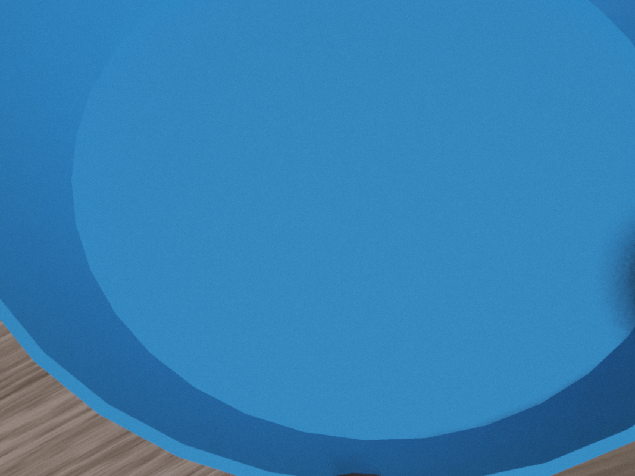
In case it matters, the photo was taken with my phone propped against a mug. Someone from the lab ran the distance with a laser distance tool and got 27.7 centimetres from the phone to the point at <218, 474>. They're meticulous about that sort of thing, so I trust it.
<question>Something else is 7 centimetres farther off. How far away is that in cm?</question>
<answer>34.7</answer>
